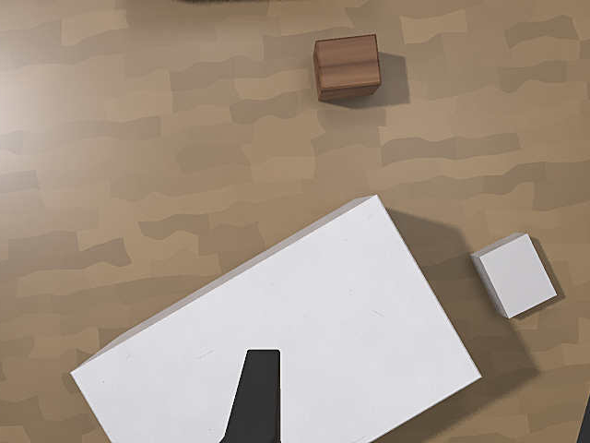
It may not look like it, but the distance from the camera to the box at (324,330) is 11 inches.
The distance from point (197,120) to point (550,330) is 8.7 inches.
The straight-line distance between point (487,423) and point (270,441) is 12.5 inches.
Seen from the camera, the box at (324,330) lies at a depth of 11 inches.
